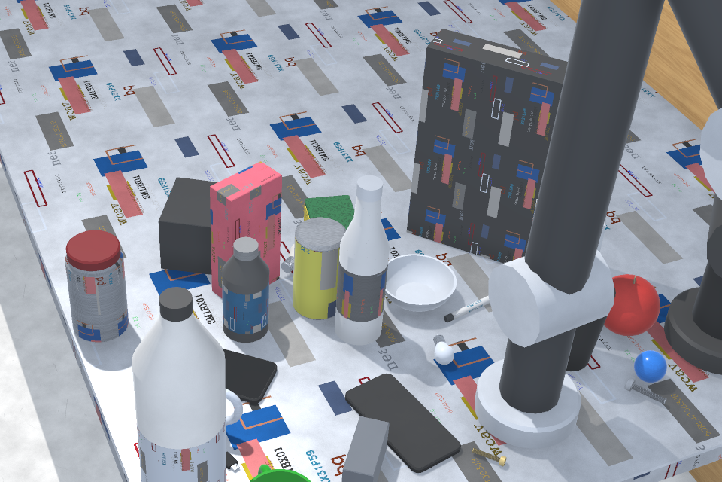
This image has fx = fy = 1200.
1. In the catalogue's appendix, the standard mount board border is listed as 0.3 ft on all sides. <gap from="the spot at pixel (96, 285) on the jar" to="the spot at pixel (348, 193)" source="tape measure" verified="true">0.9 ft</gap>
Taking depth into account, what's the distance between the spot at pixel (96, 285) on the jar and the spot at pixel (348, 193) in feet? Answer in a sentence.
The straight-line distance between the spot at pixel (96, 285) on the jar and the spot at pixel (348, 193) is 0.9 ft.
